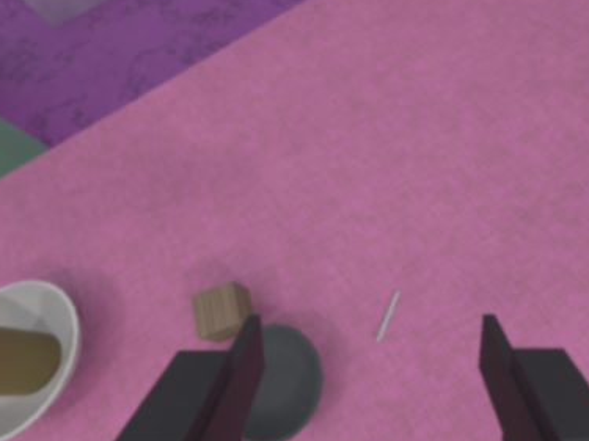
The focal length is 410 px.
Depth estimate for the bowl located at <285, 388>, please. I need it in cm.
30.5

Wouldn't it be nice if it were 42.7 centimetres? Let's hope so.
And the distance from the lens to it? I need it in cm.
30.5

